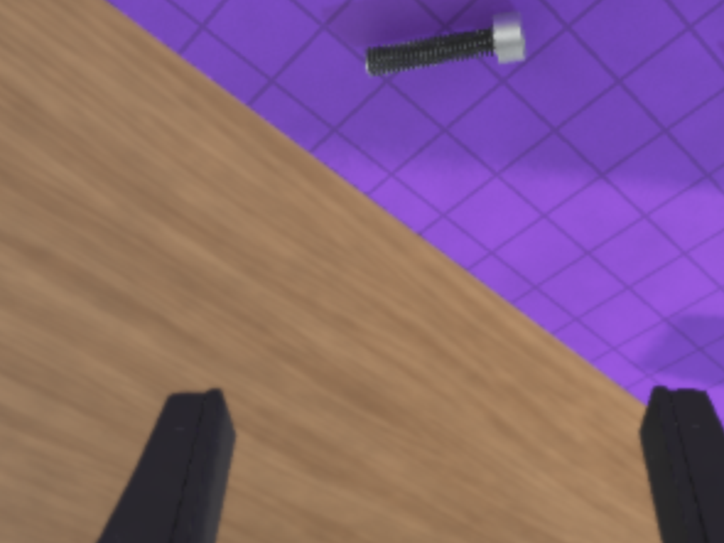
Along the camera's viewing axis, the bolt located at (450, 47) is 20.9 cm out.
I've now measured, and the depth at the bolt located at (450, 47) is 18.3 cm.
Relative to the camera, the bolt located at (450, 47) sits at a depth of 18.3 cm.
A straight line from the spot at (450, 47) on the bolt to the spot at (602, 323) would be 11 cm long.
